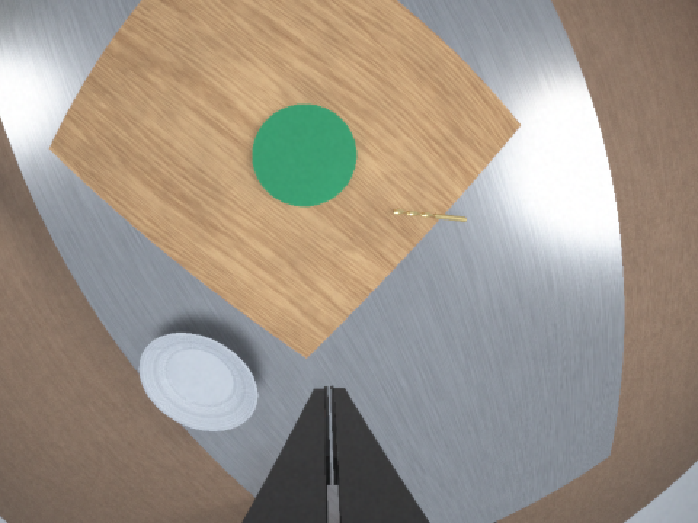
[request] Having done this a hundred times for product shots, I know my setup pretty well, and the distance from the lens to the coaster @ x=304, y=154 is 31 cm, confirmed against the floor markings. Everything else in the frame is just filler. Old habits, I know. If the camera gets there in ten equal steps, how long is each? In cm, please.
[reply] 3.1 cm
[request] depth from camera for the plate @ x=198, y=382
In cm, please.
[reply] 38 cm
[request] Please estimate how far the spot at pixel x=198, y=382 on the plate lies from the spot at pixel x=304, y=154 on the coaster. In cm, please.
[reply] 29.3 cm
